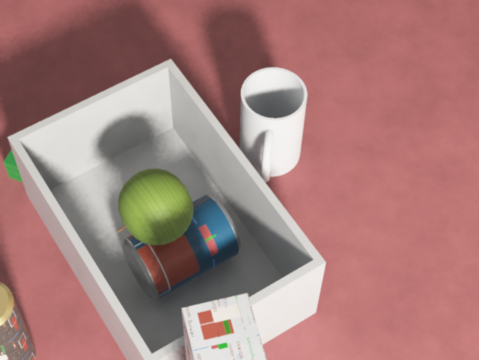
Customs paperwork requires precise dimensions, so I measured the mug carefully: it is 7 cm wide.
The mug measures 7 cm across.
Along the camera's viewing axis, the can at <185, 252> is 100 cm out.
